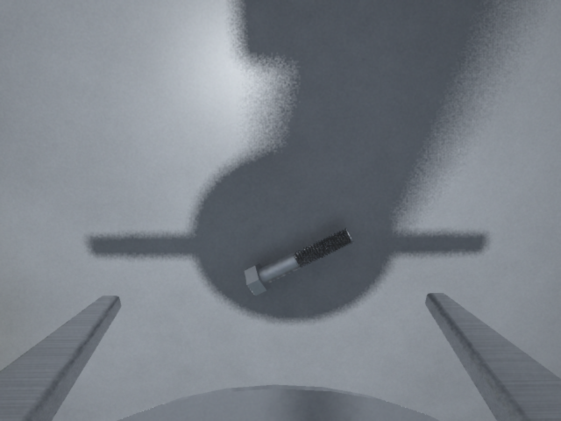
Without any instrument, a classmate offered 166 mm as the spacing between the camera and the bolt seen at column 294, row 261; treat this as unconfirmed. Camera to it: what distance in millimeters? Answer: 149
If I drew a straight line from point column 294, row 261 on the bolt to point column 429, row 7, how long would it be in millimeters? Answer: 109
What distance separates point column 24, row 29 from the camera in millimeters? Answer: 116
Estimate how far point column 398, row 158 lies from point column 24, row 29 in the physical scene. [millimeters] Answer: 145
